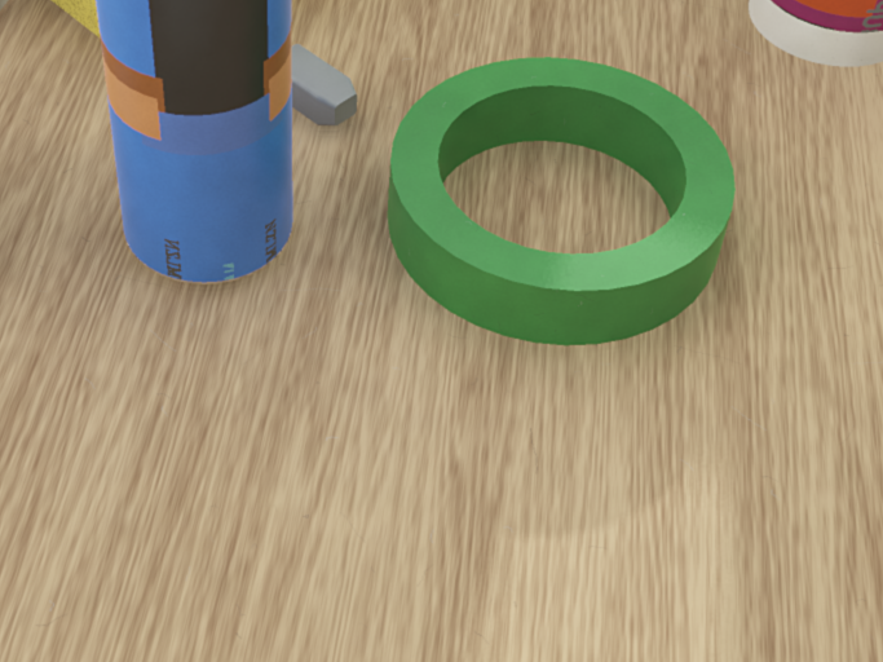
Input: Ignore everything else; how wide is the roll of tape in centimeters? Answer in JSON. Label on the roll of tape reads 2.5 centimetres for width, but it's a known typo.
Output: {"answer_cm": 10.1}
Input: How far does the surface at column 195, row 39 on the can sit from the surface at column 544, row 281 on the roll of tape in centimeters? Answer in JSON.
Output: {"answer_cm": 12.3}
